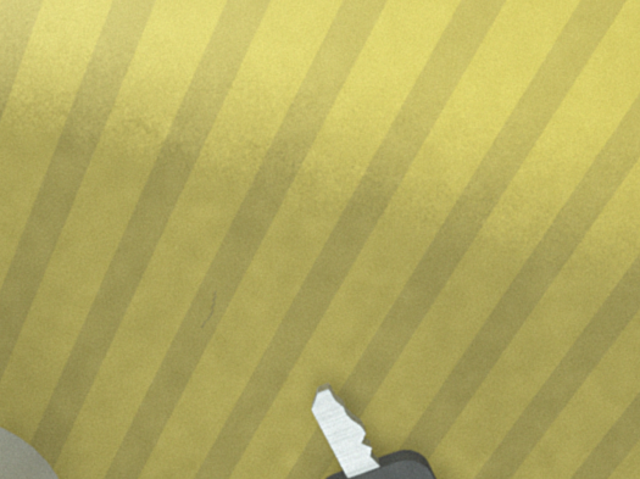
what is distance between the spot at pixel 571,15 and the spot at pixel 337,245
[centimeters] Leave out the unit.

5.6

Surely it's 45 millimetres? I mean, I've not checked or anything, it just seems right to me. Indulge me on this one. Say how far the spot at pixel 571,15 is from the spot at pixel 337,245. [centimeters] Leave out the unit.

5.6

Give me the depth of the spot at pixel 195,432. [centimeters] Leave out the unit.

15

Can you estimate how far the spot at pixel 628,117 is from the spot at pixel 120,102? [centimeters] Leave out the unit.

8.9

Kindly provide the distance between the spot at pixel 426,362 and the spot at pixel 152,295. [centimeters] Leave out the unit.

5.6

